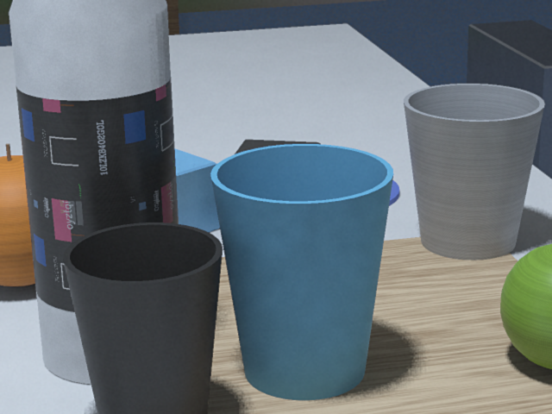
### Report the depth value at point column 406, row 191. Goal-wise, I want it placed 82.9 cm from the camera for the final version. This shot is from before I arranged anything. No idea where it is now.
88.5 cm

